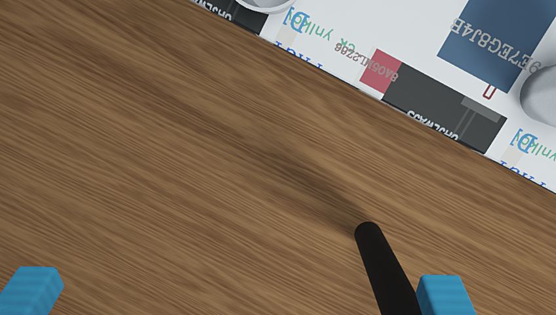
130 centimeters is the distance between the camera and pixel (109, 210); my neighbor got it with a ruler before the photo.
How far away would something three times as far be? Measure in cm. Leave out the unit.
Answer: 390
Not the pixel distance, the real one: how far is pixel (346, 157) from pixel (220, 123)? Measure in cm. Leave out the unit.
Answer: 40
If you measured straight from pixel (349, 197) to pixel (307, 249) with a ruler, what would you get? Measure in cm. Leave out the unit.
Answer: 22
